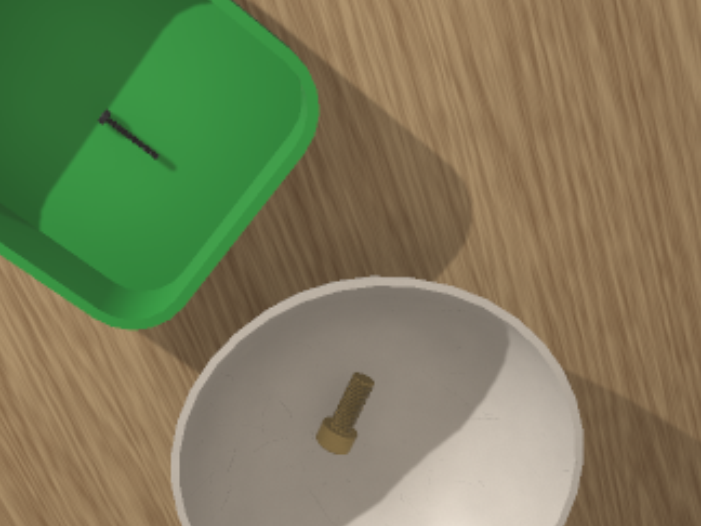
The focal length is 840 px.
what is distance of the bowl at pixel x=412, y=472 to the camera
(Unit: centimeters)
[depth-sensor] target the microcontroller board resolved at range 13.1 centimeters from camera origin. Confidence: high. 35.9 centimeters
